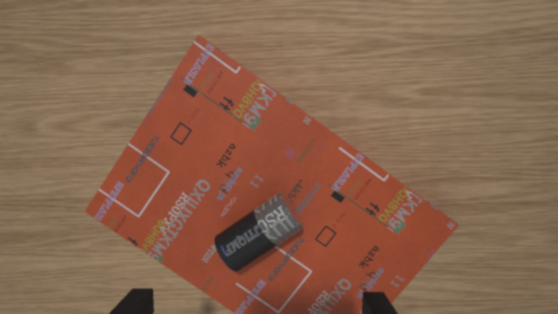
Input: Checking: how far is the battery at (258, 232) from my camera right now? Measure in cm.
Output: 20
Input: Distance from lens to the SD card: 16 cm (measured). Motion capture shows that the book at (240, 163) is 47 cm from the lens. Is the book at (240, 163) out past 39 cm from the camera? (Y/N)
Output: Y
